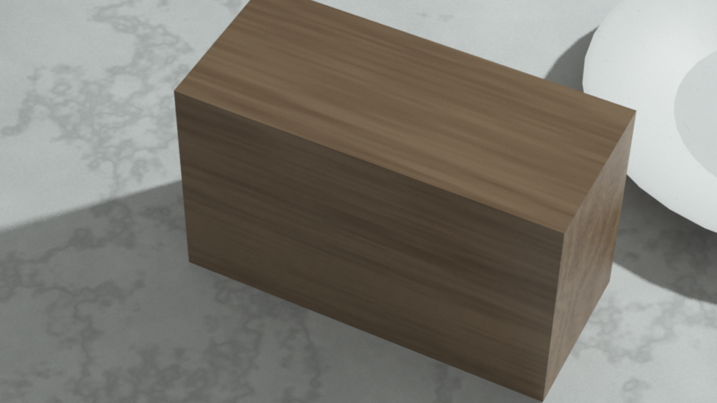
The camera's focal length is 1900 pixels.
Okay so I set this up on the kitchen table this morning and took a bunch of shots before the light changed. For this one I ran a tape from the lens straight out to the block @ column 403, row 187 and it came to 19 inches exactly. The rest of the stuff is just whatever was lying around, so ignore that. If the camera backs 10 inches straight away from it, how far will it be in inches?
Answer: 29 inches
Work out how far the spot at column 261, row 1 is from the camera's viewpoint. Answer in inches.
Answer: 20.7 inches
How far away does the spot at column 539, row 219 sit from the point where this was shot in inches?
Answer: 18.5 inches
